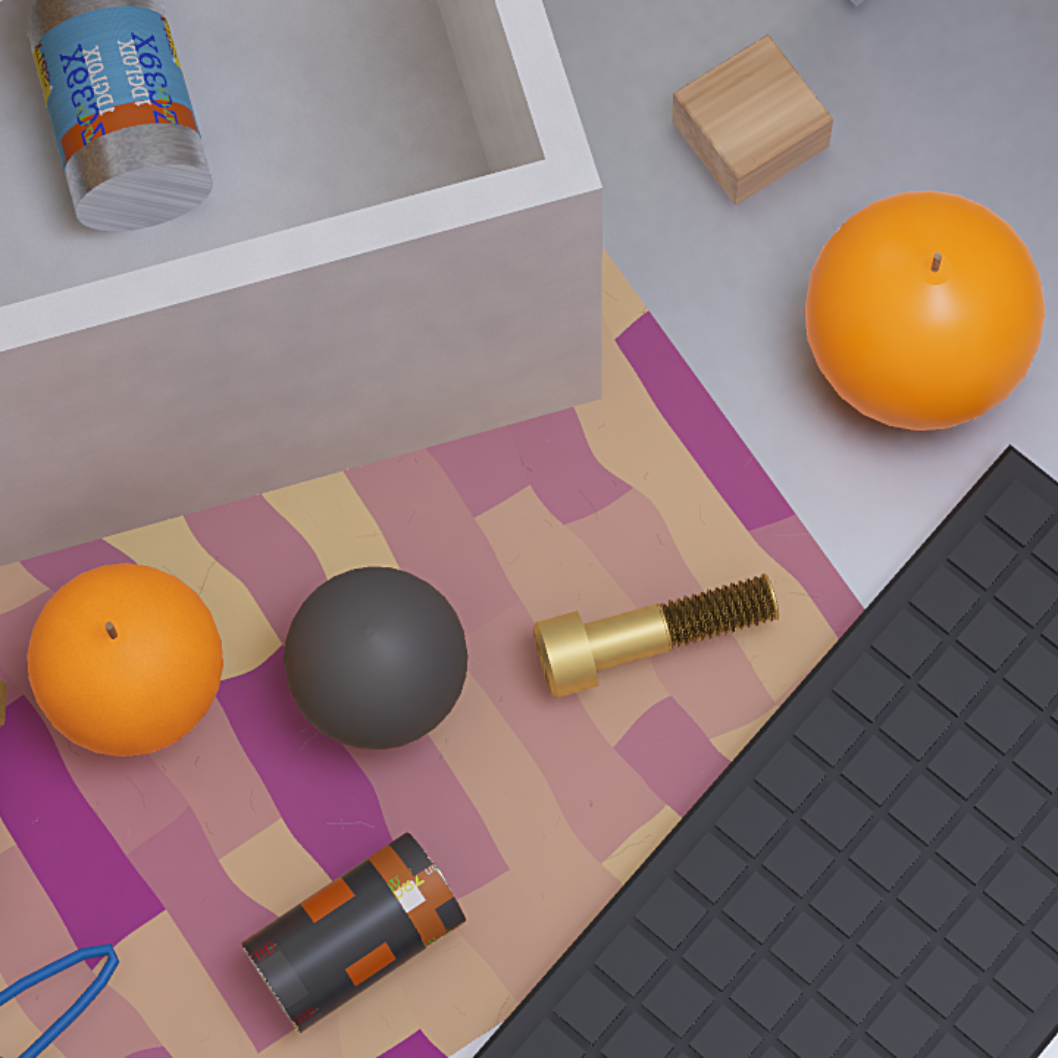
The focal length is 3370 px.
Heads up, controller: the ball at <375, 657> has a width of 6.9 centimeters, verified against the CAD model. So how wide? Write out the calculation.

Real size ≈ 6.9 cm, as given
No estimate is needed, so the answer is 6.9 cm.
